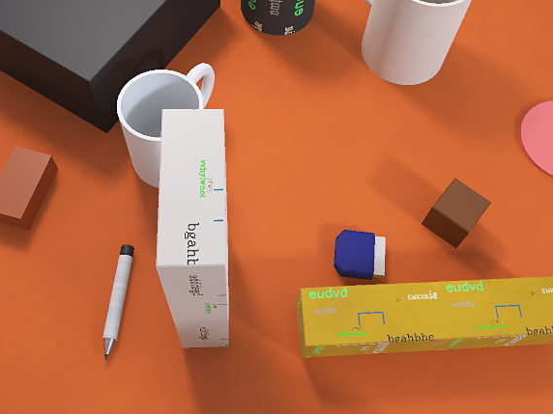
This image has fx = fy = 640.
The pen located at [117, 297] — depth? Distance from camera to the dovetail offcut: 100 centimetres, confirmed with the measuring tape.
Approximately 50.3 centimetres.
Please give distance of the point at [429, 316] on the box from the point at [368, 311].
Approximately 4.7 centimetres.
